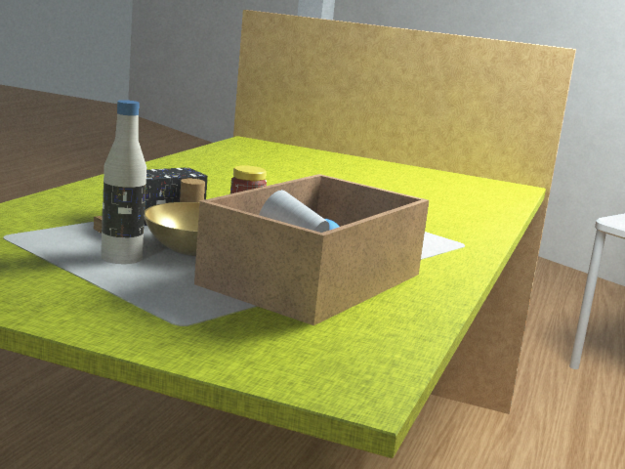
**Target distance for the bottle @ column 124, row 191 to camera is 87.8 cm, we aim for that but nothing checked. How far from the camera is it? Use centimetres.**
122.7

